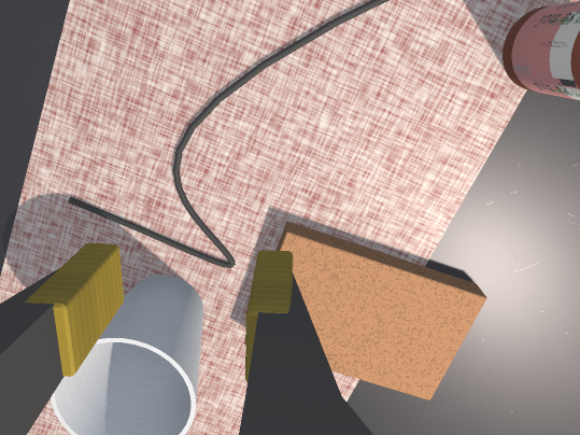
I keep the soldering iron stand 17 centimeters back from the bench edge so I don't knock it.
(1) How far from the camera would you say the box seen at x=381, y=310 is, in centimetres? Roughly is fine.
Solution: 37 centimeters
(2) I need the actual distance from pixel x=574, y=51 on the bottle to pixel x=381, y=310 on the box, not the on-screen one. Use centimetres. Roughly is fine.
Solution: 21 centimeters
